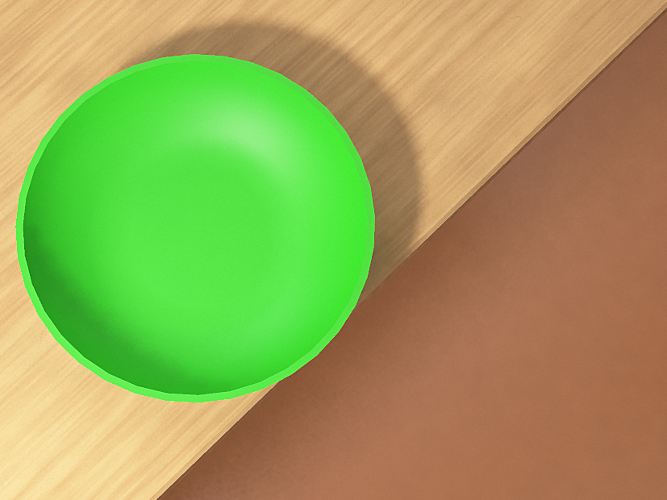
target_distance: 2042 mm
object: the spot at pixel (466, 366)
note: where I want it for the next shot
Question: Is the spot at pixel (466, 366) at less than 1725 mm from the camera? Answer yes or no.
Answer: yes

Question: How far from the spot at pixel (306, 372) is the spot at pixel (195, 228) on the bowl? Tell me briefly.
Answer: Straight line: 840 mm.

